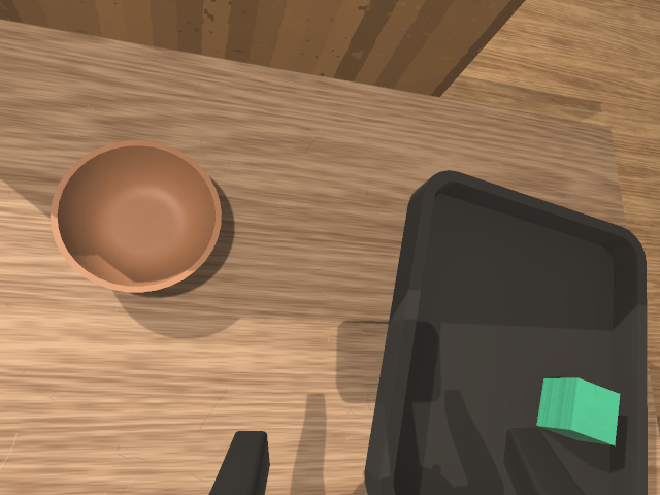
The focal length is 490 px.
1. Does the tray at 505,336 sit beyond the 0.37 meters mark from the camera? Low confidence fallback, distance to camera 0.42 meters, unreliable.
No
